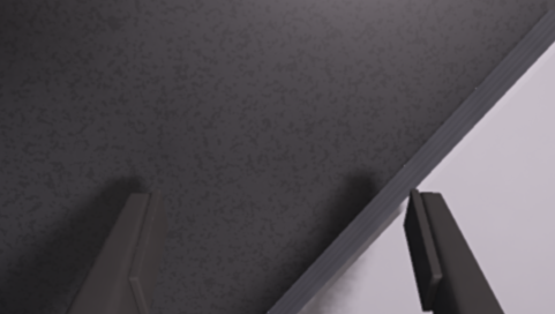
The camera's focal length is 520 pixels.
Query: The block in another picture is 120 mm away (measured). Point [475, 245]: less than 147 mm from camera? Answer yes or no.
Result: No
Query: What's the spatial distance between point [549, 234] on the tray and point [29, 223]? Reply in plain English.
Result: A string stretched from point [549, 234] on the tray to point [29, 223] would measure 190 mm.
